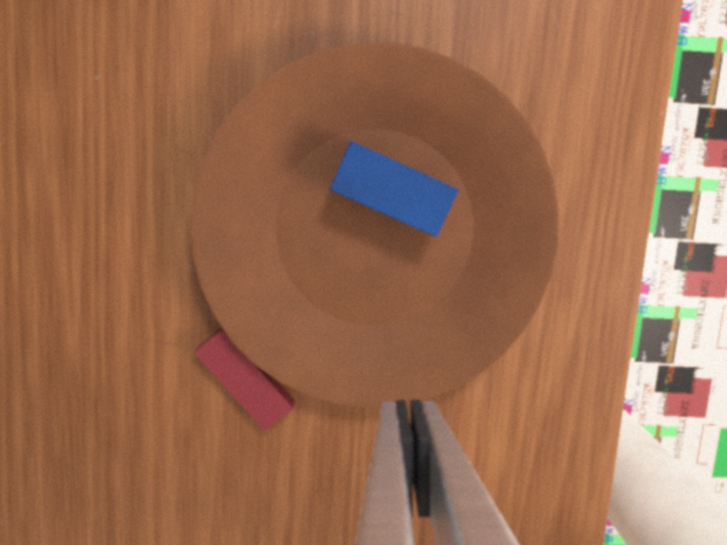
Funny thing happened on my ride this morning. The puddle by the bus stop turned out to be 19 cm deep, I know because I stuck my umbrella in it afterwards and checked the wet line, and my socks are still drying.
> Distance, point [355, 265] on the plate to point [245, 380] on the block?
9.9 cm.
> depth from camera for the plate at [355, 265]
35 cm.
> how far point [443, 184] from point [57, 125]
22.8 cm.
